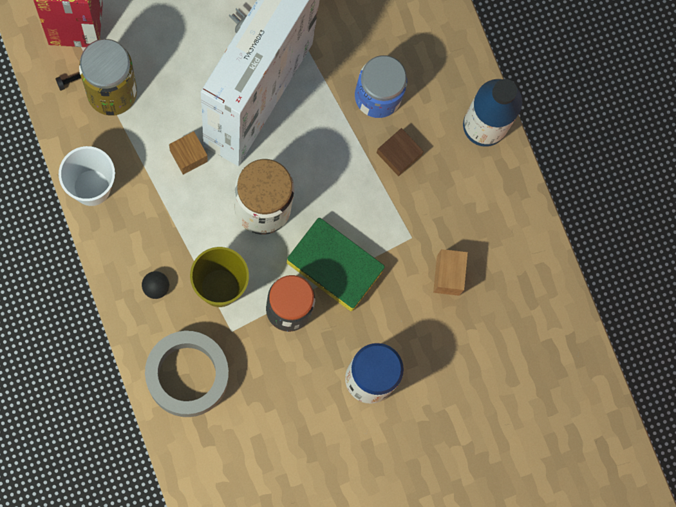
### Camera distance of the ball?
2.26 m

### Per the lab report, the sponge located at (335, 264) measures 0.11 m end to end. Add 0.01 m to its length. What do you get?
0.12 m

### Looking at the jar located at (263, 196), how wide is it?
0.07 m

